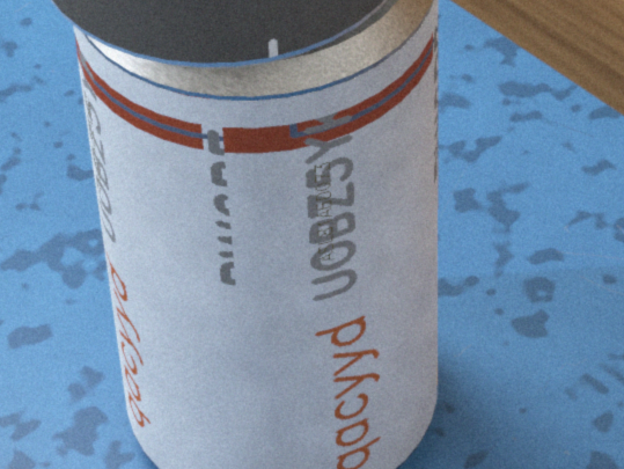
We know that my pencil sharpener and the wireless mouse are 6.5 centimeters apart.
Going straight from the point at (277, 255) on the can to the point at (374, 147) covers 2.7 centimeters.
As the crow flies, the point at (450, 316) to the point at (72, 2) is 15.4 centimeters.
